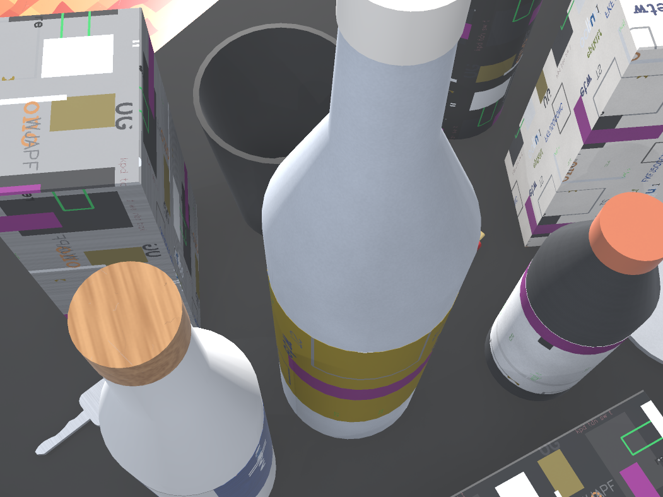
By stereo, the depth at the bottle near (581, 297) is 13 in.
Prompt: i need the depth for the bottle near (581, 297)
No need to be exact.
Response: 13 in

